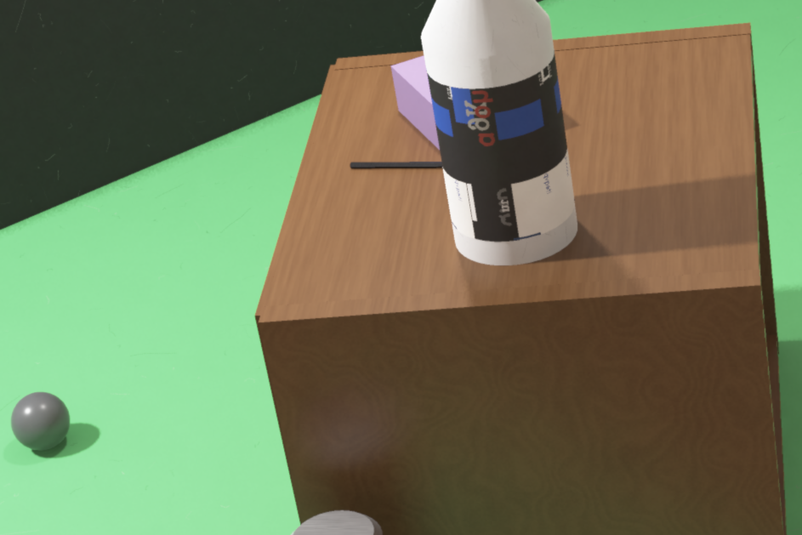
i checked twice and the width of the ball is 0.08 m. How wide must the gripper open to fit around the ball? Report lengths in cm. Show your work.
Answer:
True size = 8.0 cm (given)
Answer: 8.0 cm
